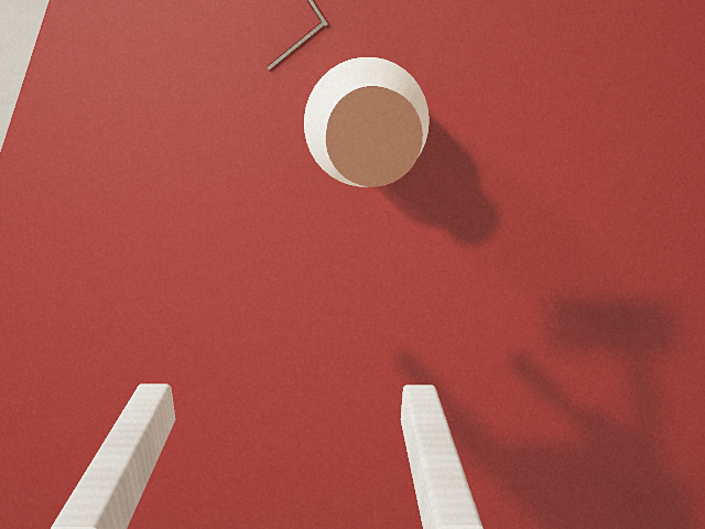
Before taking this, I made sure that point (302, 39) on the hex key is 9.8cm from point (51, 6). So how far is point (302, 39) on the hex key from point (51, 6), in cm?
9.8cm.

